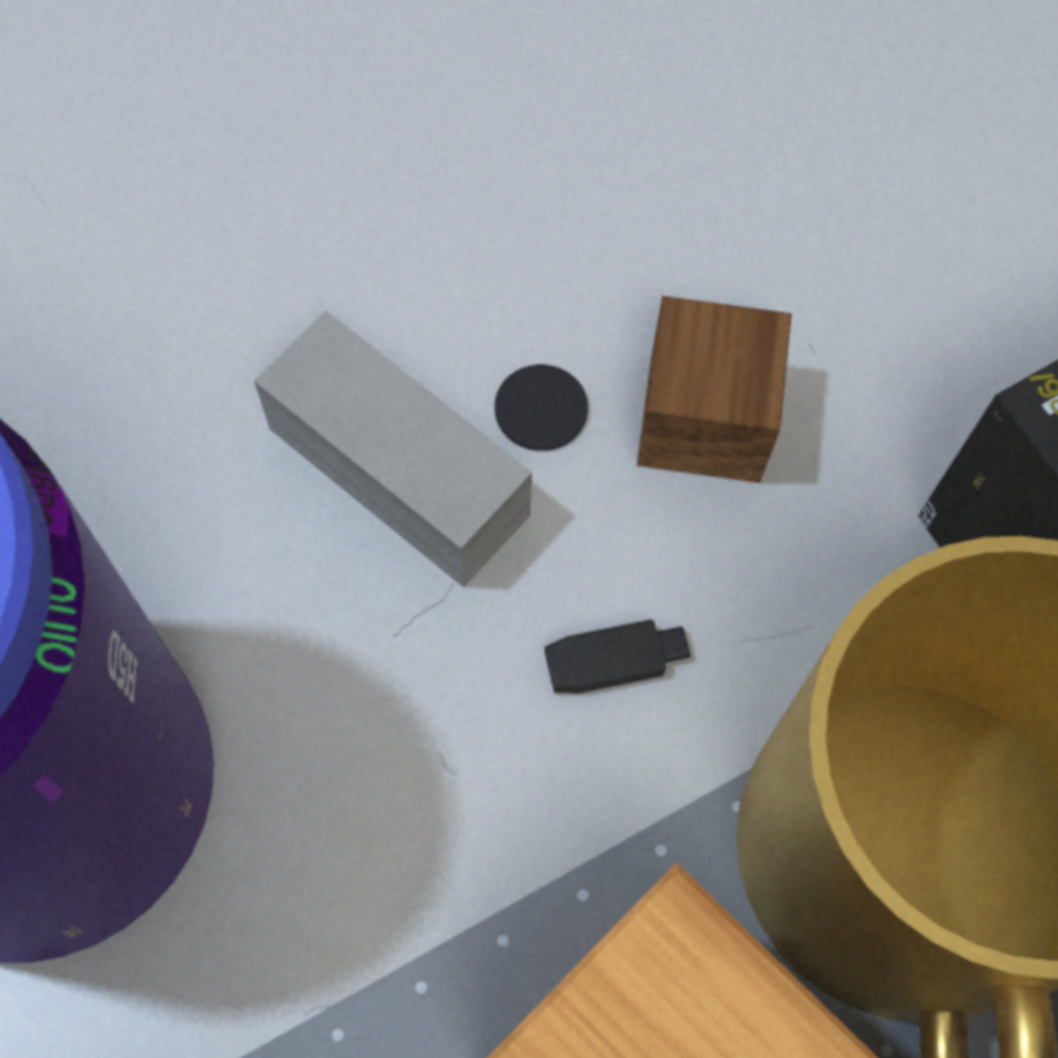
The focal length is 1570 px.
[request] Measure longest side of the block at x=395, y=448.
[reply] 7.1 cm
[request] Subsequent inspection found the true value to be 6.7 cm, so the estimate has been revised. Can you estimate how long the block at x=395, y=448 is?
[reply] 6.7 cm
